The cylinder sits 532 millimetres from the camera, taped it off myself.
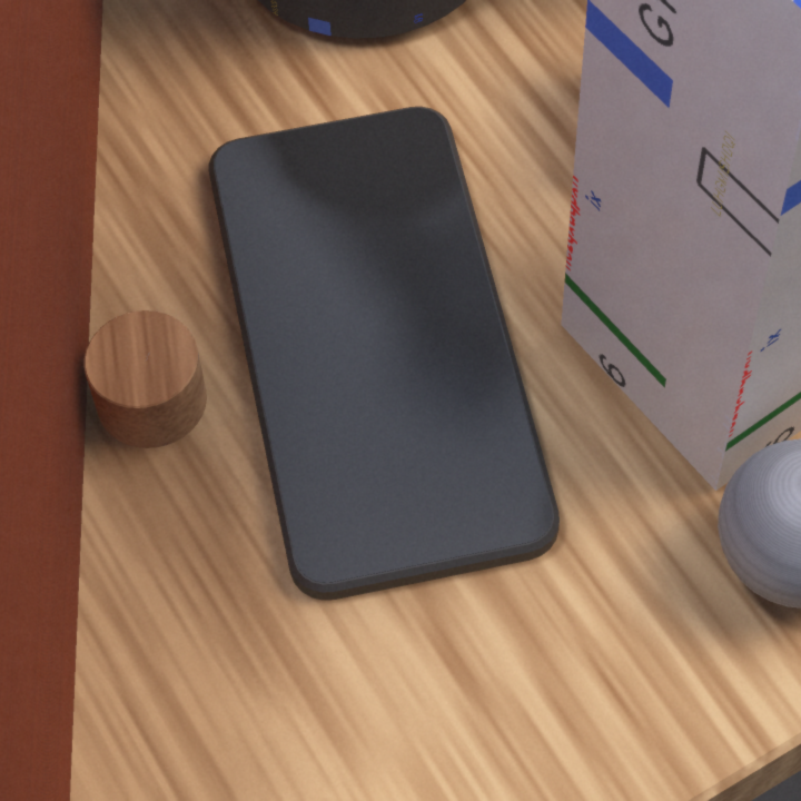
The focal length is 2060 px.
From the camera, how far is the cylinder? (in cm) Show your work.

Depth ≈ 53.2 cm, as given
There's nothing to calculate: the depth is 53.2 cm.
